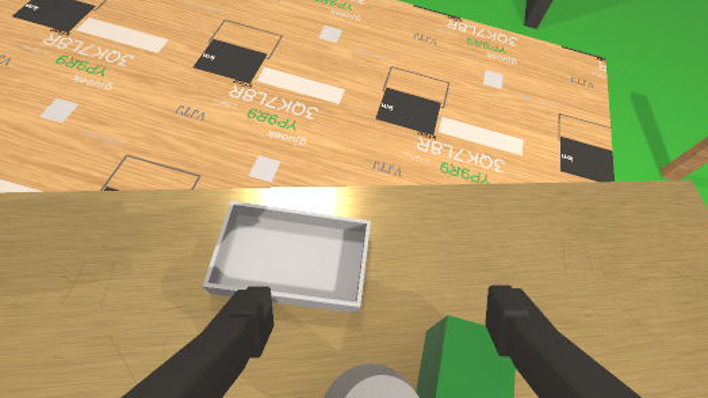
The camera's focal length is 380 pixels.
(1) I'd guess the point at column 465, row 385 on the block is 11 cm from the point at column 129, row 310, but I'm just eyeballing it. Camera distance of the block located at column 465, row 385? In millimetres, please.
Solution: ~191 mm
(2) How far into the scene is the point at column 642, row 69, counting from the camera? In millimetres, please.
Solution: ~1598 mm
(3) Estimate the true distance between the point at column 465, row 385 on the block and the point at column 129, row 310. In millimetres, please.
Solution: ~207 mm
